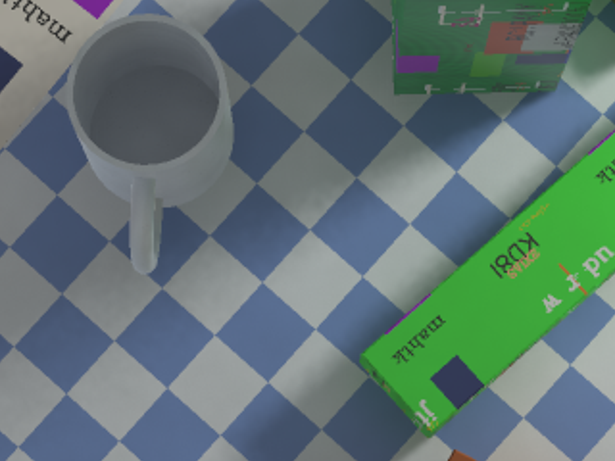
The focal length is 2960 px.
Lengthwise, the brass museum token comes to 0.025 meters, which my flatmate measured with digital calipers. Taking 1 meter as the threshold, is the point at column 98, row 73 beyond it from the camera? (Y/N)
Y
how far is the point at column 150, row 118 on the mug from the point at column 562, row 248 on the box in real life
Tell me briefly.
About 0.2 meters, straight-line.
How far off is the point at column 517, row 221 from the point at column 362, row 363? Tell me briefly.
Straight line: 0.1 meters.
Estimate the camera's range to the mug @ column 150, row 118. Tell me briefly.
It's about 1.3 meters away.
